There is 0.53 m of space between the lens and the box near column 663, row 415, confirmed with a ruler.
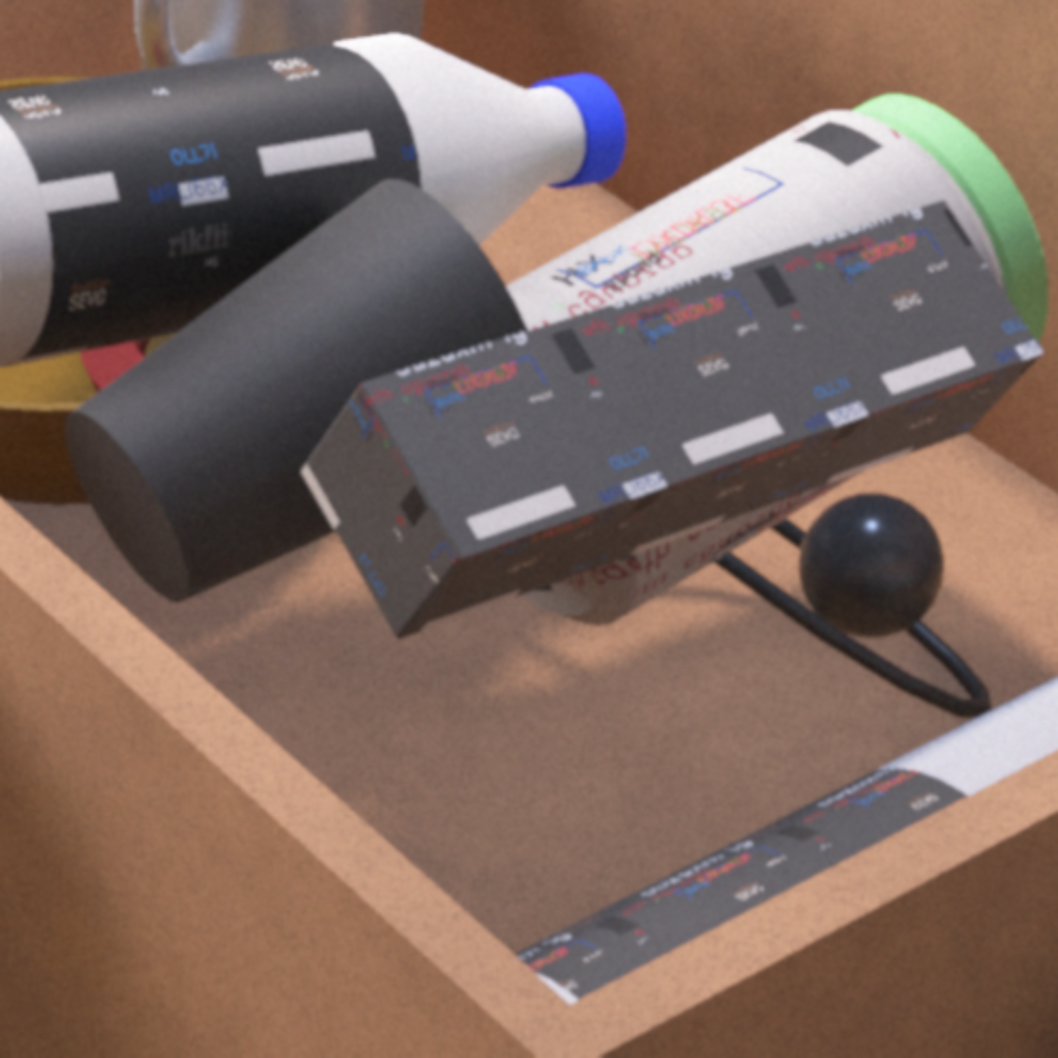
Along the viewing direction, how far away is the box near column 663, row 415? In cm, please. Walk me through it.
Depth = 53.0 cm (your figure)
Answer: 53.0 cm
